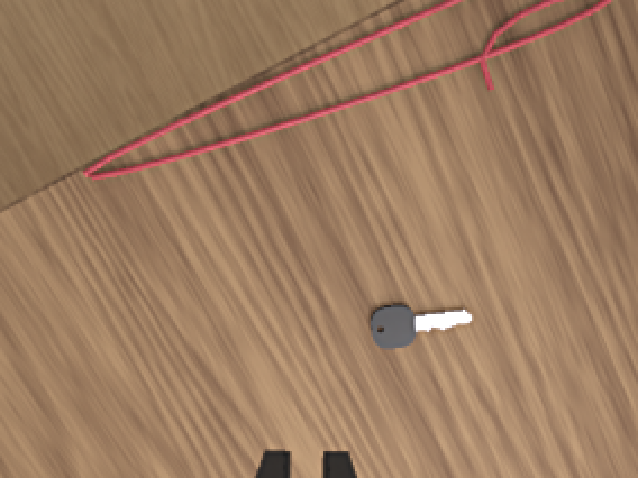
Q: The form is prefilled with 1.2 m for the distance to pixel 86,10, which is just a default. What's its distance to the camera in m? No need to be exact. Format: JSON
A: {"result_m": 0.97}
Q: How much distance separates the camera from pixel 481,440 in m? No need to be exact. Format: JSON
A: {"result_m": 0.42}
